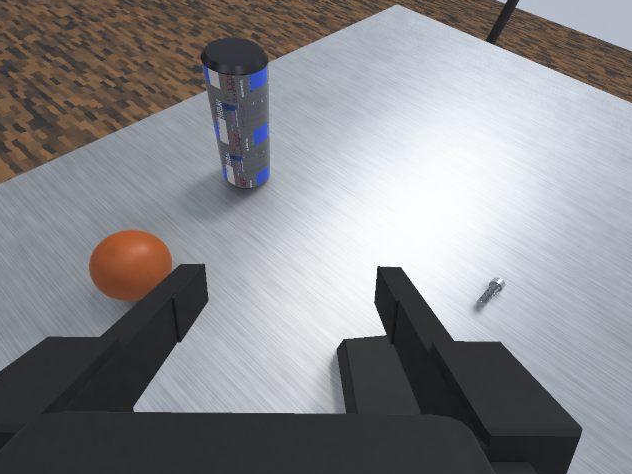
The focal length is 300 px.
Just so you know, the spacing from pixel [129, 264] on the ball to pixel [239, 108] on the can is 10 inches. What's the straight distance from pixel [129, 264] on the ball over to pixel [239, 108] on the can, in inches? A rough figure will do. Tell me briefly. Straight line: 10 inches.
